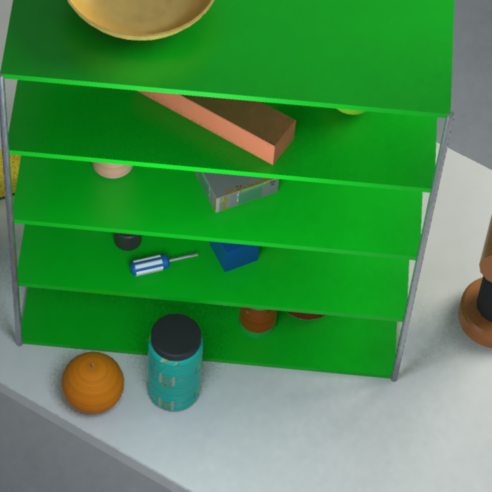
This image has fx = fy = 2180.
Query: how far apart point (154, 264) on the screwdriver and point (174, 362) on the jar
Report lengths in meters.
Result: 0.13
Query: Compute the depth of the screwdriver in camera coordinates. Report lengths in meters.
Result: 2.85
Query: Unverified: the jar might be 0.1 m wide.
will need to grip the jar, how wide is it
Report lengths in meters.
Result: 0.07
